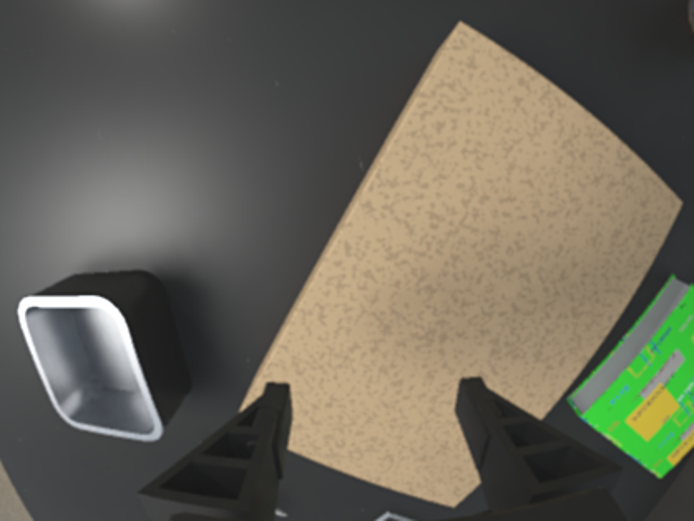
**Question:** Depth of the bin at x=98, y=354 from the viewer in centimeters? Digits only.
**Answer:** 25.1

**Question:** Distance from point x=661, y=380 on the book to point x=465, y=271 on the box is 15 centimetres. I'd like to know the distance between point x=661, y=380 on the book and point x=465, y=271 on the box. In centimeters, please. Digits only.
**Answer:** 15

